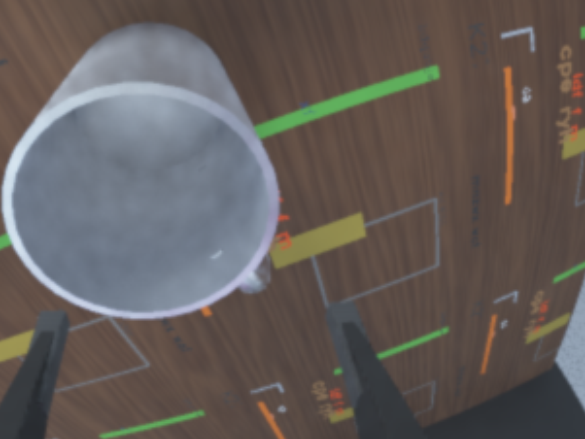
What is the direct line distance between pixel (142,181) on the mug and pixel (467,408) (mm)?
507

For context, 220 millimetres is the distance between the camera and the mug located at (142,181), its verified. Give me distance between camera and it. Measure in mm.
220

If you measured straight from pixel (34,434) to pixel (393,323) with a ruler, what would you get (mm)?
324

